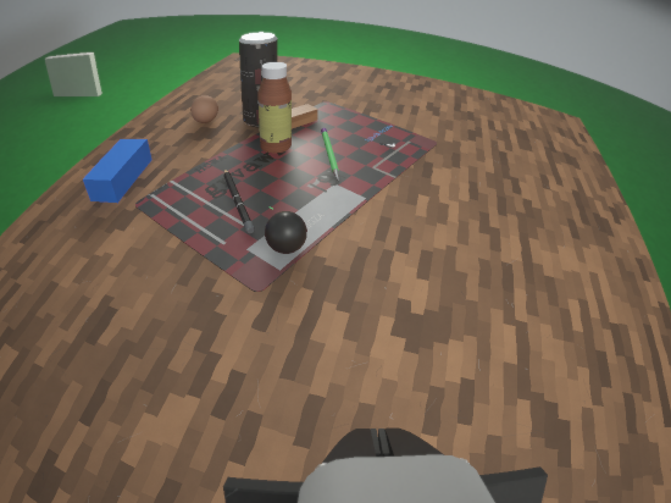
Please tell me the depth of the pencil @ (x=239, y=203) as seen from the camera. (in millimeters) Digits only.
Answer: 422
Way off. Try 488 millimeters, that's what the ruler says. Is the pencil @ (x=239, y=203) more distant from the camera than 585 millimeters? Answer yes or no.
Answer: no
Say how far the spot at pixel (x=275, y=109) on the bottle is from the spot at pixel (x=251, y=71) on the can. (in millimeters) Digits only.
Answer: 102
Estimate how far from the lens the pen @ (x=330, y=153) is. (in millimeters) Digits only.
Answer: 586
